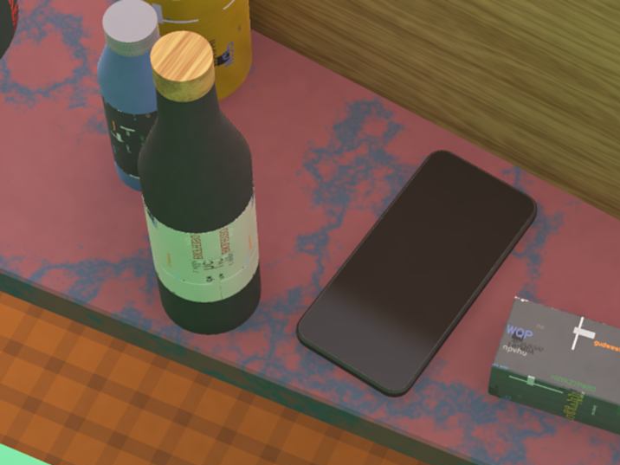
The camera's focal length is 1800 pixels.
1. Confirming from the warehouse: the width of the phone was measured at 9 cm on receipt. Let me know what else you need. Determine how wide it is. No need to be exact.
9 cm
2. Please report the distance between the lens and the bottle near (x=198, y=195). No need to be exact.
107 cm
